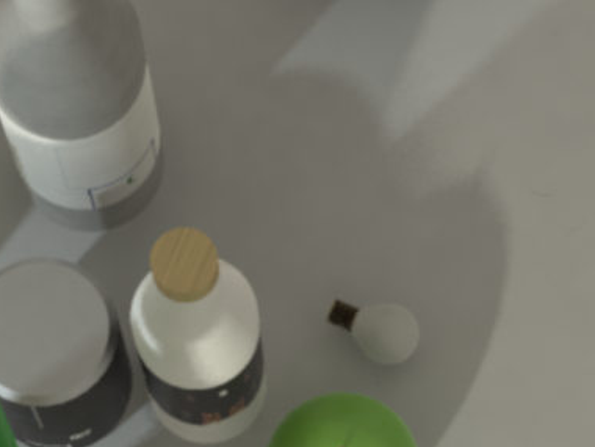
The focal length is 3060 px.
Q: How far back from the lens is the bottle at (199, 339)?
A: 1.41 metres.
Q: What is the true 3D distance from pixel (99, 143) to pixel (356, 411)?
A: 0.18 metres.
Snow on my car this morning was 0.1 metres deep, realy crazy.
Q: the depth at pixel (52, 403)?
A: 1.46 metres.
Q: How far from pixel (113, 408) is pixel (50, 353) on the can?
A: 0.08 metres.
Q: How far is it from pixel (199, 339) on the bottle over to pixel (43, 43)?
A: 0.15 metres.
